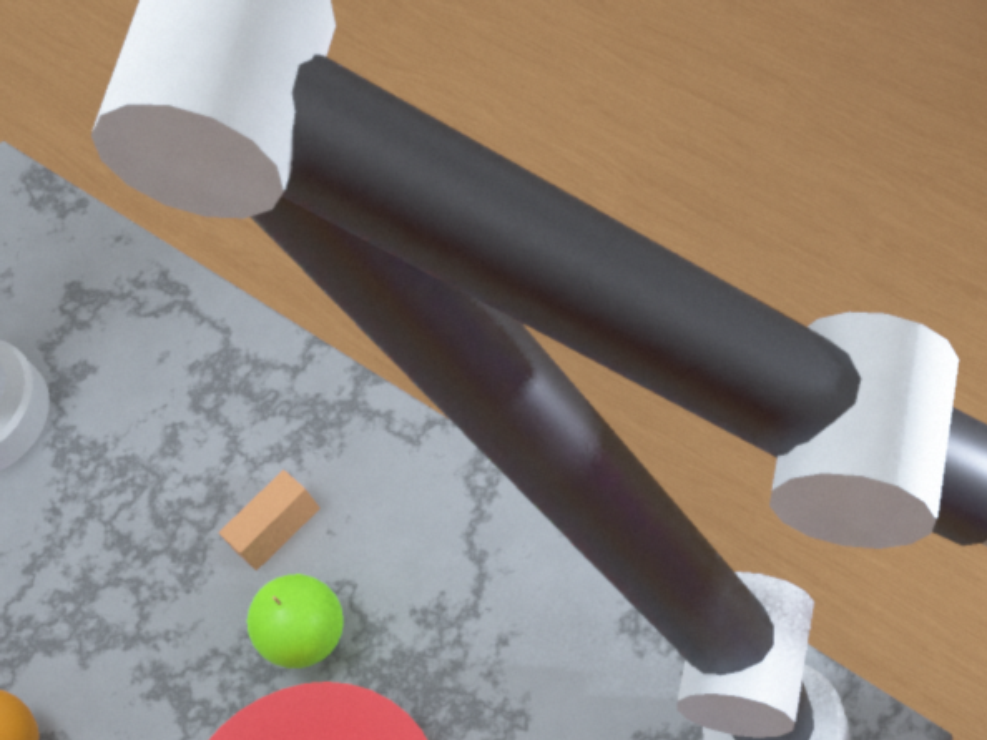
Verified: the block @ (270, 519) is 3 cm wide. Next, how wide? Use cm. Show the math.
True size ≈ 3.0 cm (given)
Answer: 3.0 cm
